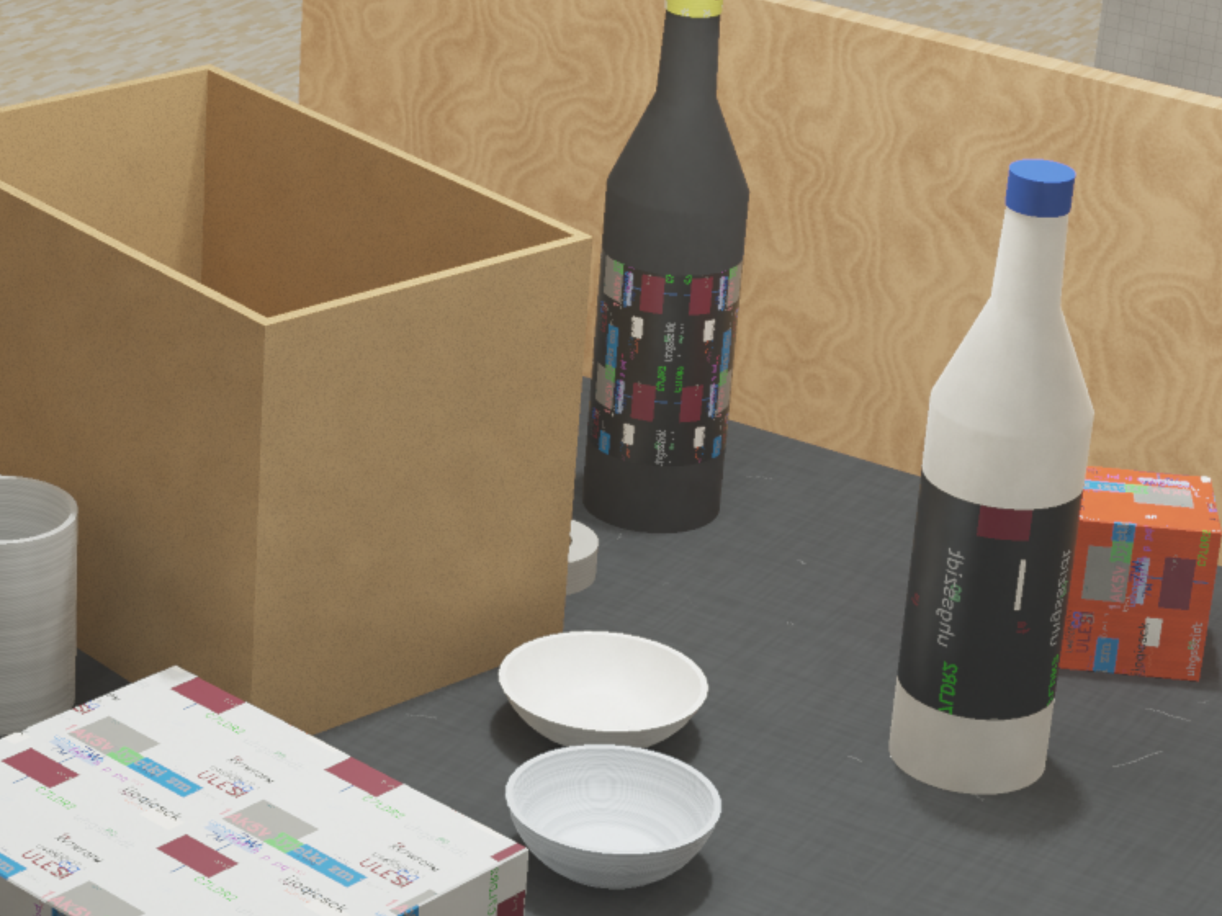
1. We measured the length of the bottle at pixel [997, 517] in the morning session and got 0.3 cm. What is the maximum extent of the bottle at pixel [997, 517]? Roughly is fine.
Roughly 0.3 m. The 0.3 cm figure must have the wrong number or unit.
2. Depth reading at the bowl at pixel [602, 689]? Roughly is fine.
Roughly 1.8 m
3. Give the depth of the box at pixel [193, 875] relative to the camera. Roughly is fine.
Roughly 1.5 m
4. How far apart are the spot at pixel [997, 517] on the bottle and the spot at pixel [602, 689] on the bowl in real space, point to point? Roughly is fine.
Roughly 0.2 m
